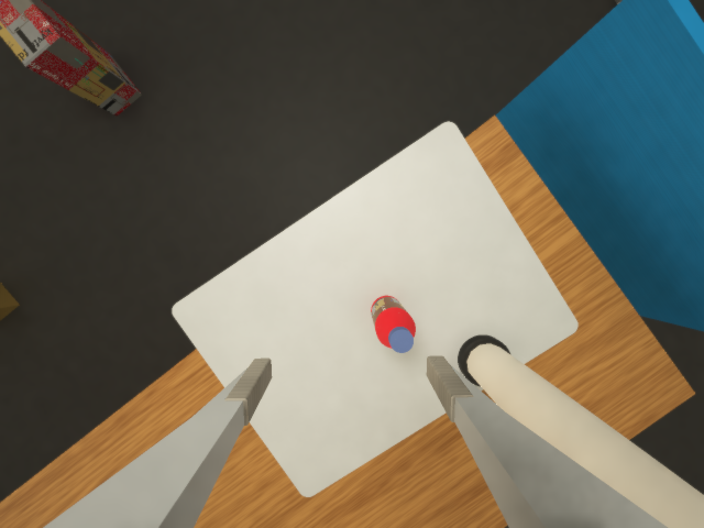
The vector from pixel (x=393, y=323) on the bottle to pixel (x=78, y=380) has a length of 1635 mm.
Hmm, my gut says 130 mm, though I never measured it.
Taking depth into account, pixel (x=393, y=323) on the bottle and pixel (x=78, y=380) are 1635 mm apart.
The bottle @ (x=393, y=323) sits 373 mm from the camera.
